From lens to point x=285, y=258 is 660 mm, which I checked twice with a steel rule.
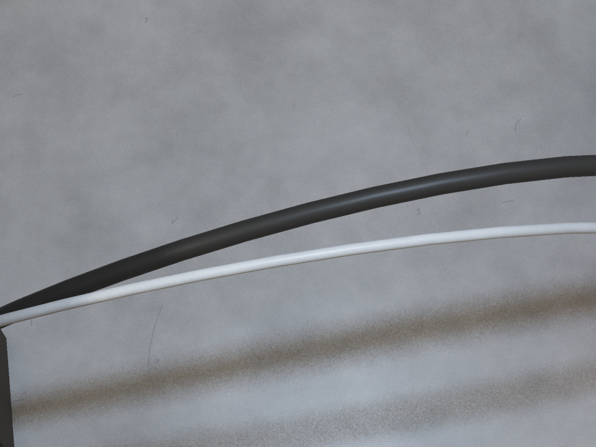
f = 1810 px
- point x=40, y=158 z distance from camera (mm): 927
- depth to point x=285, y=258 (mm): 660
